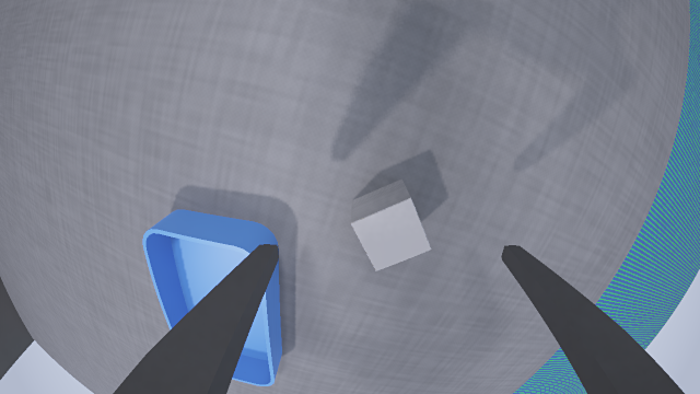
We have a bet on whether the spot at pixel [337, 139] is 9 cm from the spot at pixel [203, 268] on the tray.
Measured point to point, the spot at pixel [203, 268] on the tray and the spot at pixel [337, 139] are 12 cm apart.
